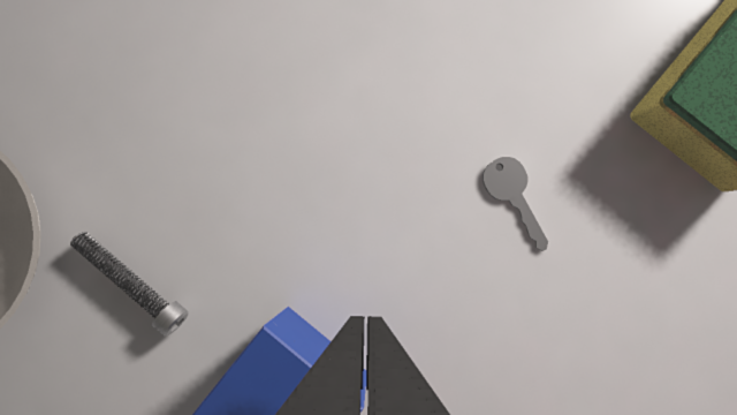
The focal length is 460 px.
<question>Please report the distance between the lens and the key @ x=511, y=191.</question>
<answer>about 23 cm</answer>
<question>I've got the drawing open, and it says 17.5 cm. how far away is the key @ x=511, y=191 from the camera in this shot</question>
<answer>17.5 cm</answer>
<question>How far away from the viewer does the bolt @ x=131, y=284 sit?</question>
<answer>about 16.9 cm</answer>
